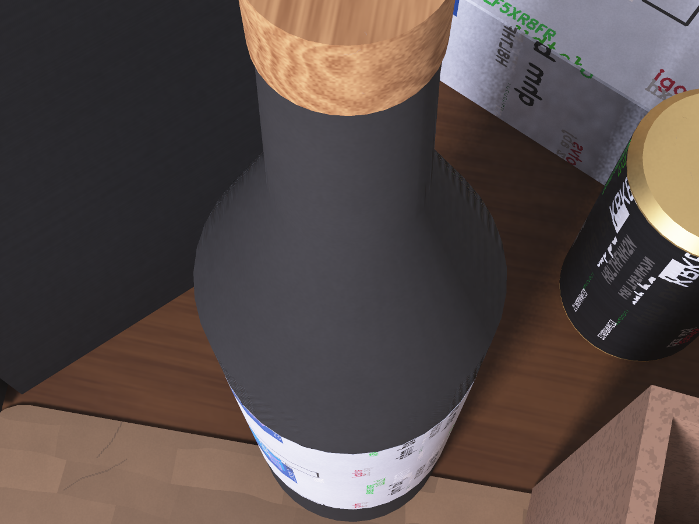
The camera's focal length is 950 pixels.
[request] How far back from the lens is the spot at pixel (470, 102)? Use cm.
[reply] Relative to the camera, the spot at pixel (470, 102) sits at a depth of 46.5 cm.
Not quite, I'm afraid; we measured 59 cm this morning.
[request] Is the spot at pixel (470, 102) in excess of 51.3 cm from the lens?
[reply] Yes
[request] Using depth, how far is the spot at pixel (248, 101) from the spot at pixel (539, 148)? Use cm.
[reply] The segment joining the spot at pixel (248, 101) and the spot at pixel (539, 148) has a length of 22.6 cm.
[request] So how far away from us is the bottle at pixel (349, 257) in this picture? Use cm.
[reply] The depth of the bottle at pixel (349, 257) is 22.7 cm.
